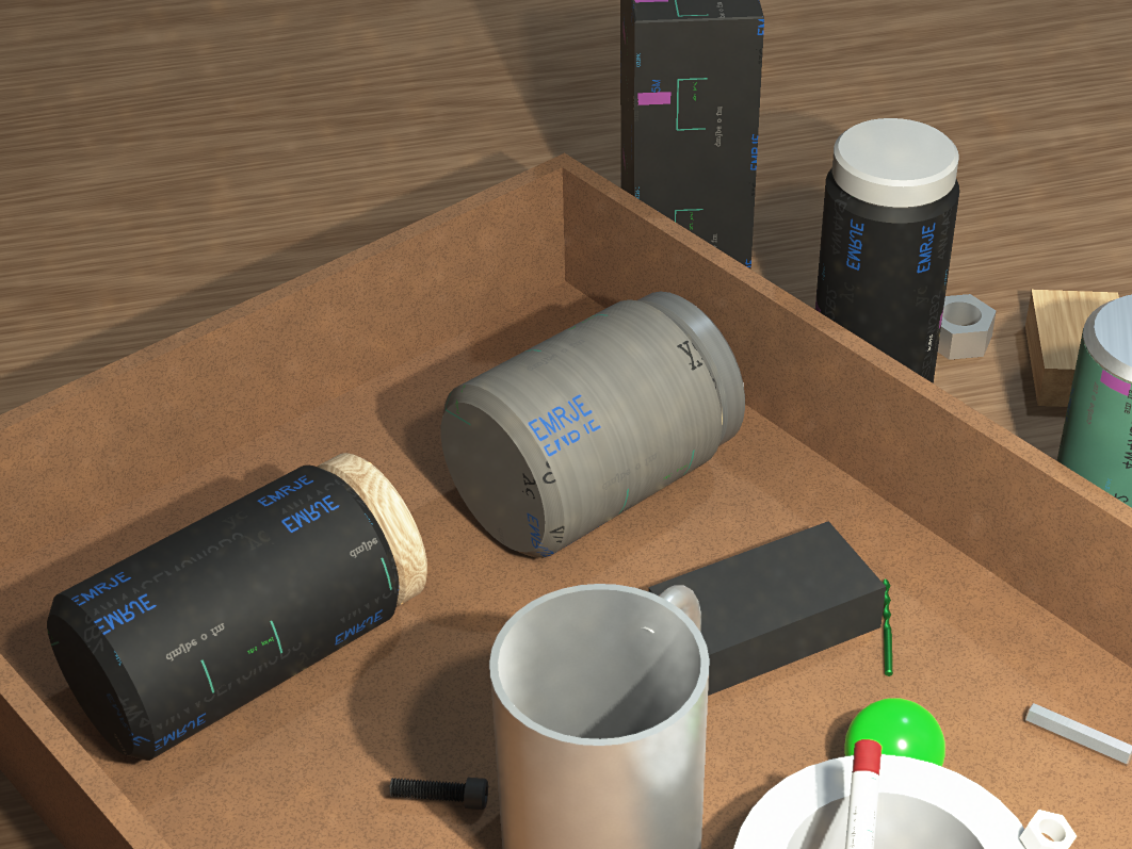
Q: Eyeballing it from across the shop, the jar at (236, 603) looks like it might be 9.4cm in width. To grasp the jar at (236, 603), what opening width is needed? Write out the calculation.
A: Distance ≈ 77.9 cm
Endpoints: (198, 521), (283, 682)
Apparent size = √((283 - 198)² + (682 - 521)²) = 182 px
Focal length ≈ 1910 px
True size = distance · apparent size / focal length = 77.9 · 182 / 1910 = 7.4 cm
